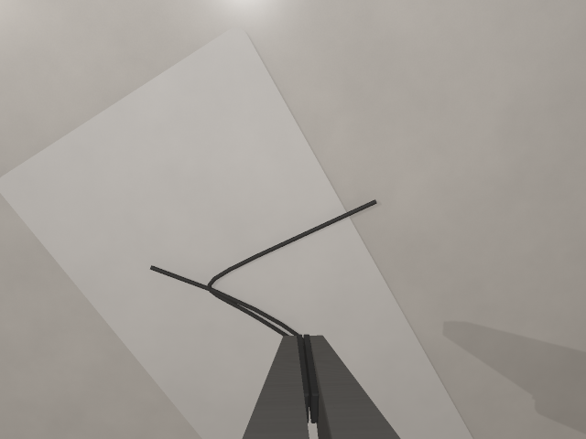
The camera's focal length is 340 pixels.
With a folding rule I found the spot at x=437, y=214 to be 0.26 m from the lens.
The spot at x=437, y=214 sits 0.26 m from the camera.
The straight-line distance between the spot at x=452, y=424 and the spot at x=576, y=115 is 0.28 m.
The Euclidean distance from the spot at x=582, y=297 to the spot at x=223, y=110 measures 0.33 m.
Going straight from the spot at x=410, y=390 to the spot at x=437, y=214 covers 0.16 m.
